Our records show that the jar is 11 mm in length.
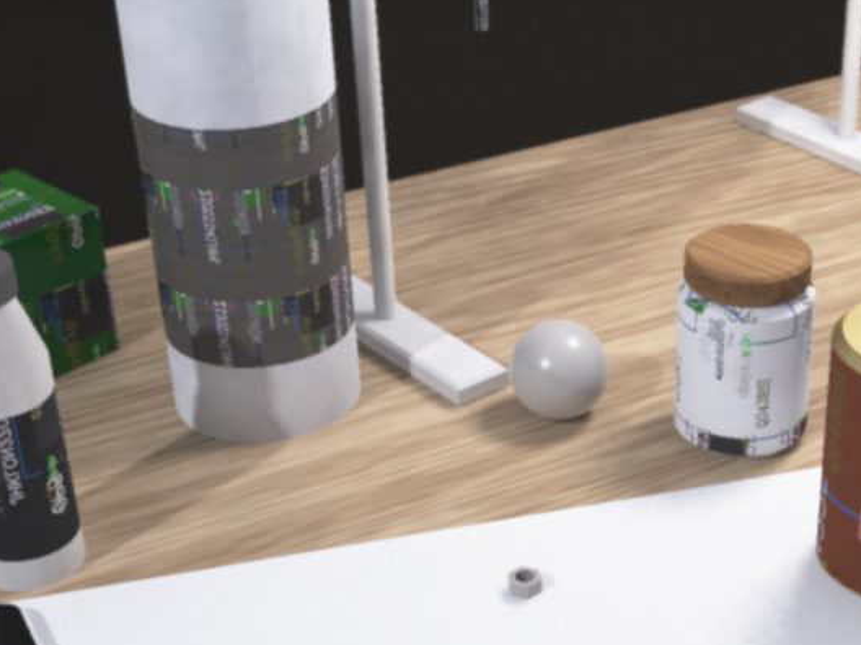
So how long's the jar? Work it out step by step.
11 mm can't be right, so I'll go by the picture.
Depth ≈ 82.2 cm
Edges: (742, 458), (747, 224)
Apparent size = √((747 - 742)² + (458 - 224)²) = 234 px
Focal length ≈ 1830 px
Physical size = depth · apparent size / focal length = 82.2 · 234 / 1830 = 10.5 cm
